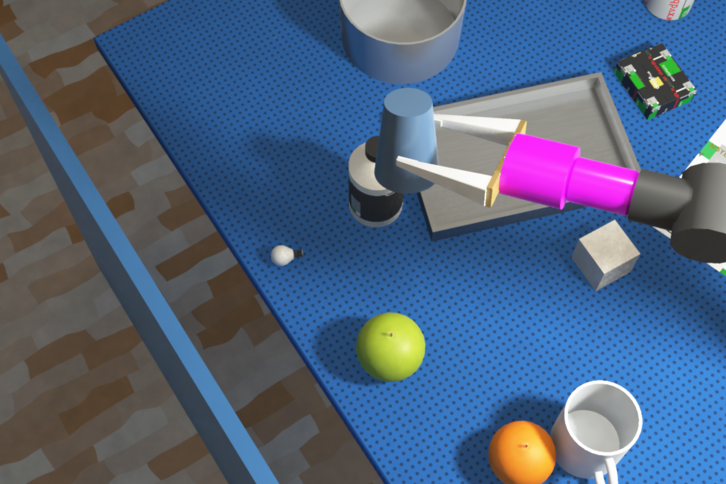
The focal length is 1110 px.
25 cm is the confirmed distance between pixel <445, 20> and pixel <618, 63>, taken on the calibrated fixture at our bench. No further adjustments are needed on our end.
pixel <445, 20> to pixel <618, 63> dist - 25 cm
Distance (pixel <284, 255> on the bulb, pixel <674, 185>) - 54.7 cm
